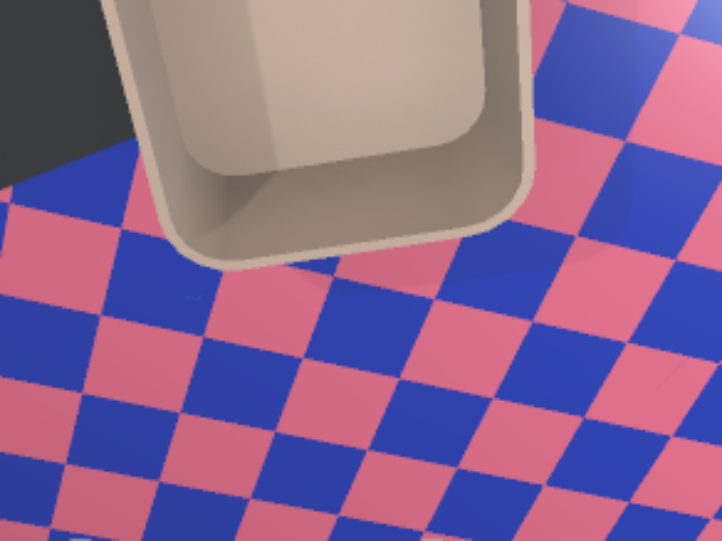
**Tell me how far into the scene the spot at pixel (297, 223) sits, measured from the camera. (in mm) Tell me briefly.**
Roughly 316 millimetres from the viewpoint.

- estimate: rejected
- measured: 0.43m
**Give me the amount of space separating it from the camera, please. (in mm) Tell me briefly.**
430 millimetres.

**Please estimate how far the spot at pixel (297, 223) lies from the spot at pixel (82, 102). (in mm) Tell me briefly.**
Straight line: 120 millimetres.

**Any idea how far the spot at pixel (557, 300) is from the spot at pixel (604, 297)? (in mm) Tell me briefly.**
Straight line: 25 millimetres.

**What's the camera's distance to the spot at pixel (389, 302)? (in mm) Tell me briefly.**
The depth is 531 millimetres.

